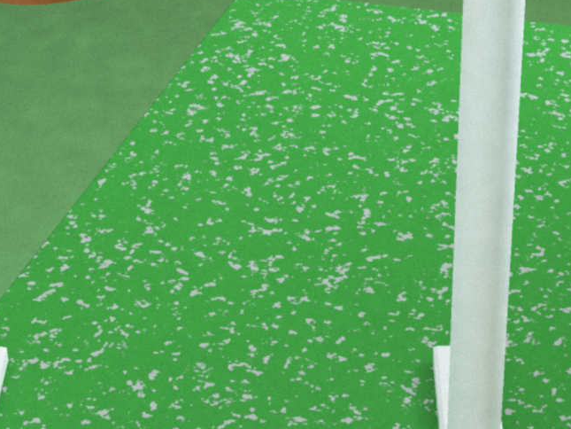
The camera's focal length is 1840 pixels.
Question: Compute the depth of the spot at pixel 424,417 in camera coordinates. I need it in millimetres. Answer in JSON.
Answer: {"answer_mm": 924}

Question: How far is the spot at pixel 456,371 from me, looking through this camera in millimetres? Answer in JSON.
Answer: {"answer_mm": 858}

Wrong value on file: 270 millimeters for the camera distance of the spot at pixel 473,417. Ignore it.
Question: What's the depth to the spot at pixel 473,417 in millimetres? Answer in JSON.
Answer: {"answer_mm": 866}

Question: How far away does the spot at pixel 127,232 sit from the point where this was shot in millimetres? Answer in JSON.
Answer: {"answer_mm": 1078}

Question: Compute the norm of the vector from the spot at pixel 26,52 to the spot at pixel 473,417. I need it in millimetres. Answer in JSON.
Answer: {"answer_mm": 2476}

